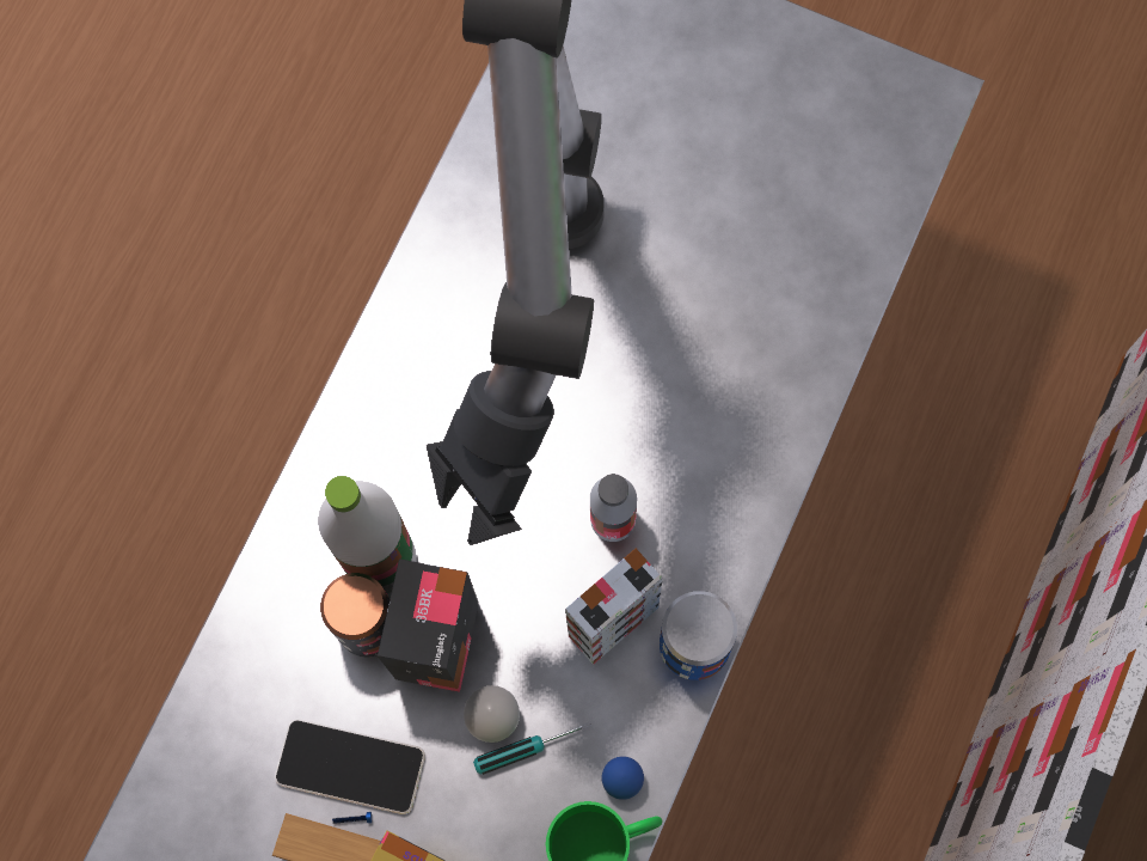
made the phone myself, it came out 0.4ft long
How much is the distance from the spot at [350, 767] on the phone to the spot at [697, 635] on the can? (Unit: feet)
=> 1.1ft
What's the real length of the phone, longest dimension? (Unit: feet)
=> 0.4ft
